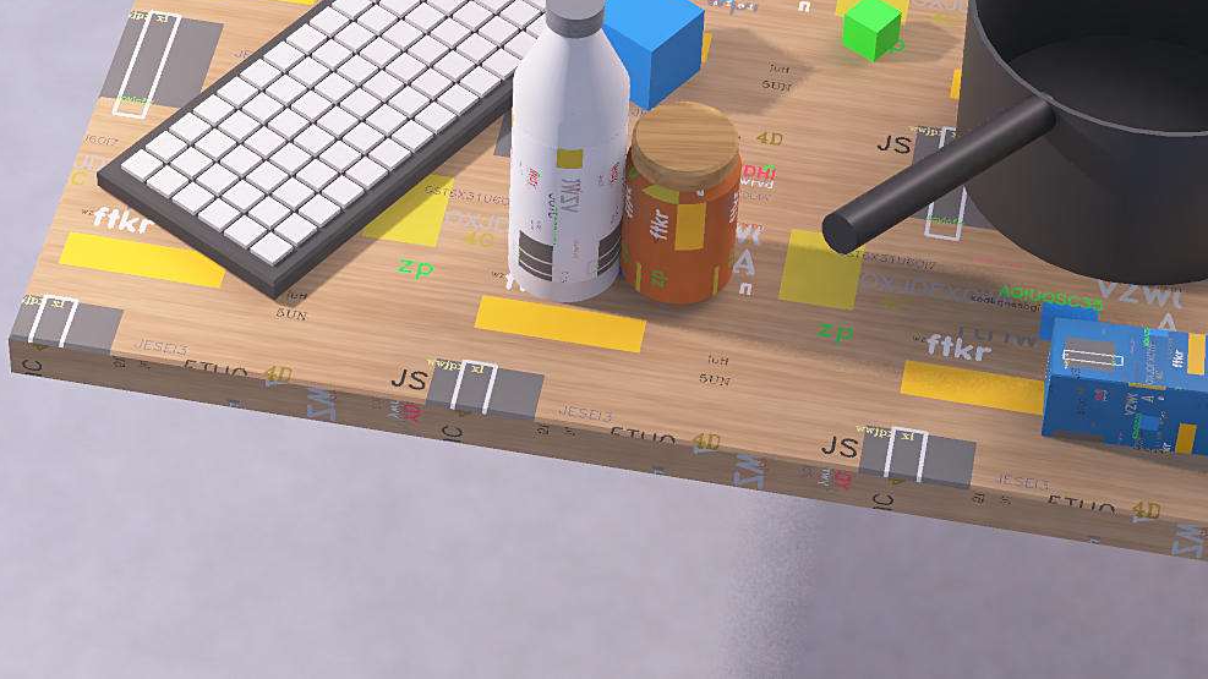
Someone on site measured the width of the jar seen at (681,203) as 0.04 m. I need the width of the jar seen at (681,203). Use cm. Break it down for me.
Real size = 4.0 cm (your figure)
Answer: 4.0 cm
